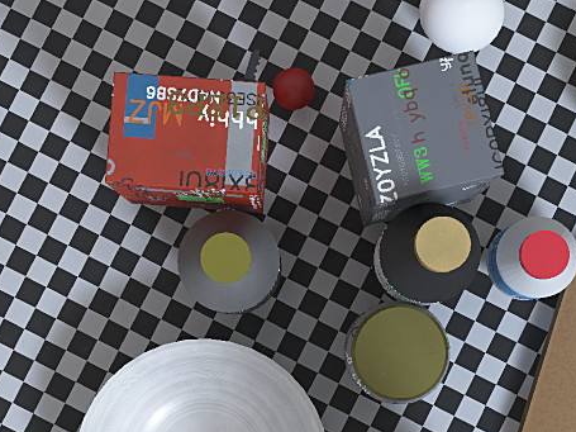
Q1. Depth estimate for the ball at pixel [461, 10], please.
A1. 1148 mm

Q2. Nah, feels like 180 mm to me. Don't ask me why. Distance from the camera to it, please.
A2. 1148 mm

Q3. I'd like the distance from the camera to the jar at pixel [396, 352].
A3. 1079 mm

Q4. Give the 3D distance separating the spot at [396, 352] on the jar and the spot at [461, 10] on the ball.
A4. 233 mm

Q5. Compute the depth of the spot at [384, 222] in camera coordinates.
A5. 1194 mm

